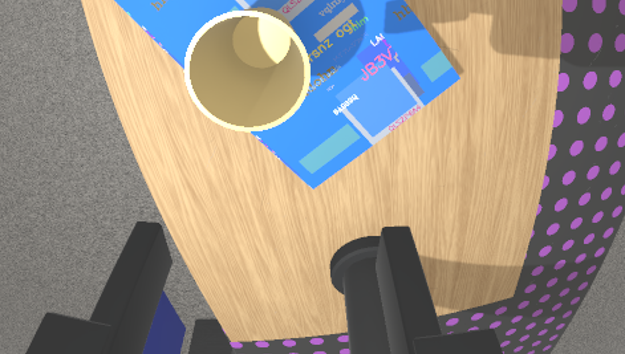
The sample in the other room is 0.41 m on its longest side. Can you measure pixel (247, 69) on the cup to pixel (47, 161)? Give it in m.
1.46
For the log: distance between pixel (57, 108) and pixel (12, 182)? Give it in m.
0.55
